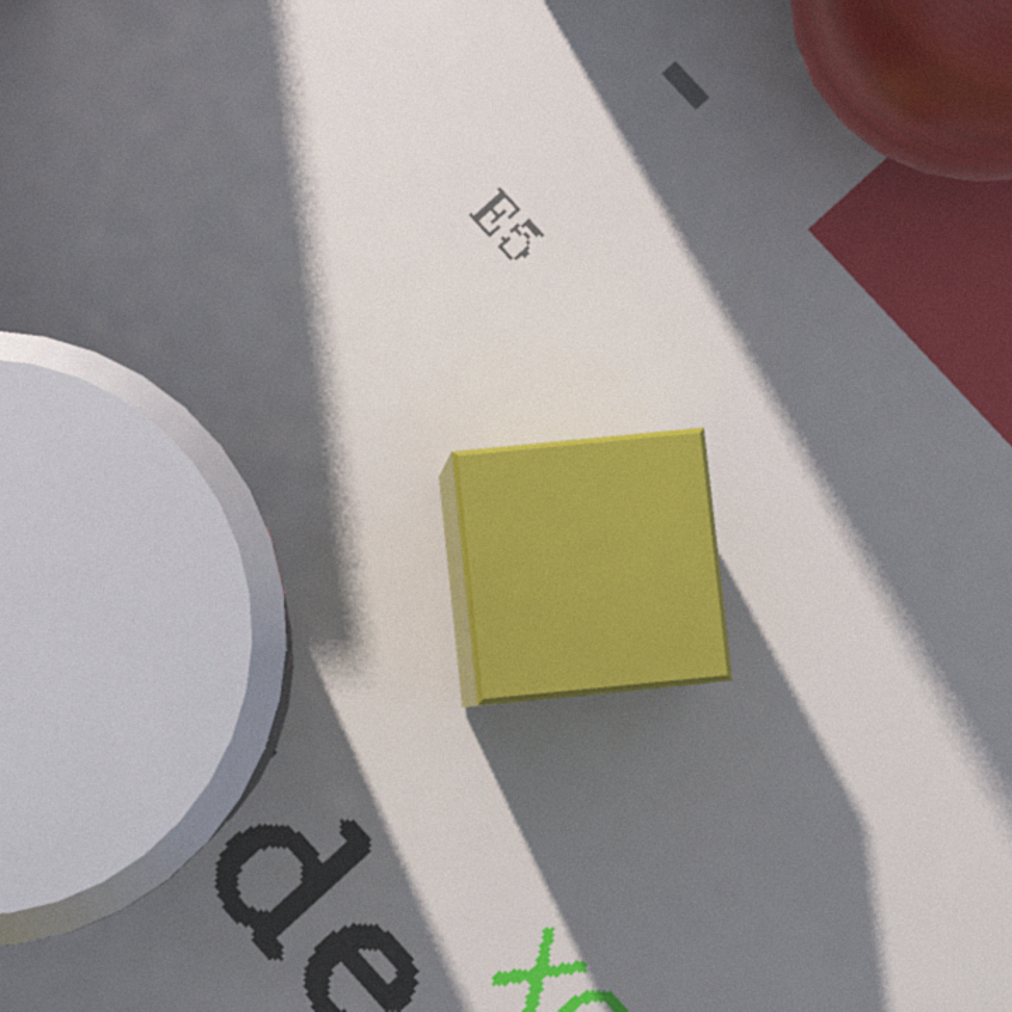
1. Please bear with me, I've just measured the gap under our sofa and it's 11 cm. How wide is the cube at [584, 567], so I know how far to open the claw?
4 cm
